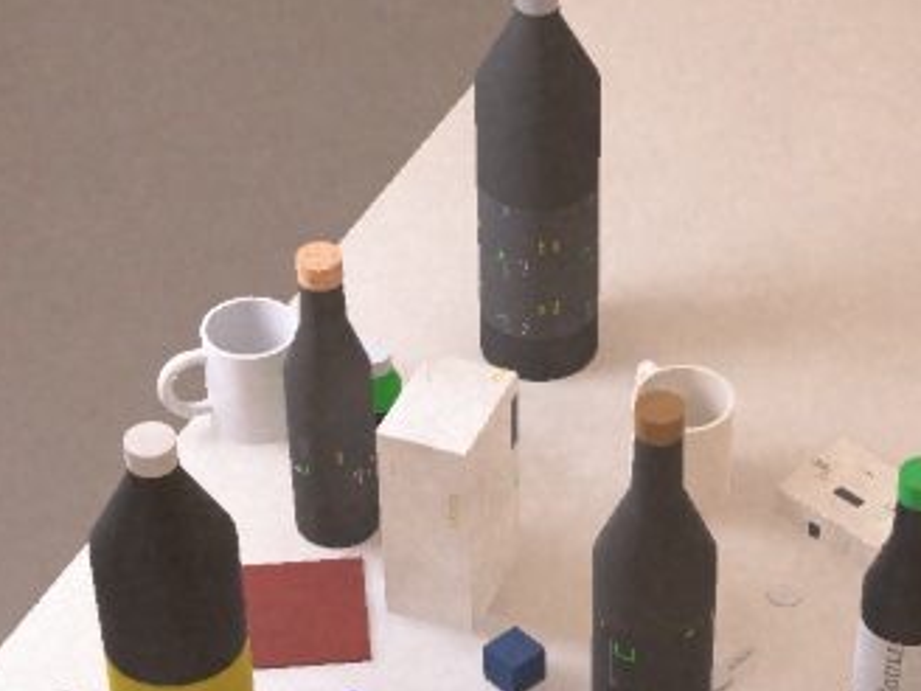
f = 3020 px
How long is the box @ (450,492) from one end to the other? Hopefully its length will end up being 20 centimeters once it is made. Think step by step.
Depth ~ 201.2 cm
Endpoints: (447, 358), (447, 627)
Span in pixels = 627 - 358 = 269 px
Physical span = depth * span in pixels / focal length = 201.2 * 269 / 3020 = 17.9 cm
